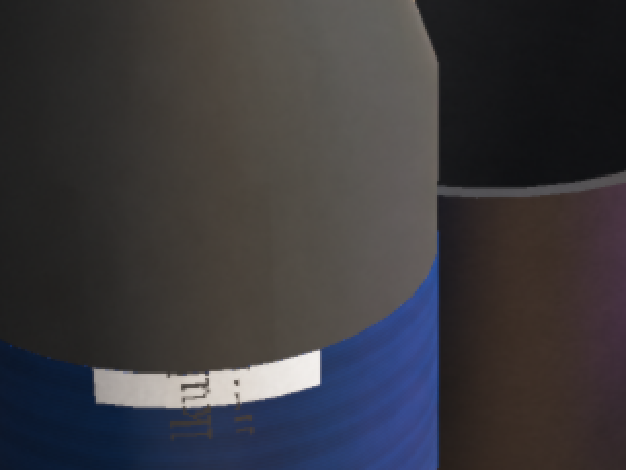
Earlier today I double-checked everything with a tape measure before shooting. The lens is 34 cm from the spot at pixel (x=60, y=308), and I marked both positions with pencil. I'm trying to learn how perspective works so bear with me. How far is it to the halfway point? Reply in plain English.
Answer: That comes to 17 cm.
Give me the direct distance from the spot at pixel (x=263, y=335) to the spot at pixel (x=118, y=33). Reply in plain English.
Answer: 4.9 cm
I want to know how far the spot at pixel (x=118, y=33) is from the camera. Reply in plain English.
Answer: 32.4 cm from the camera.
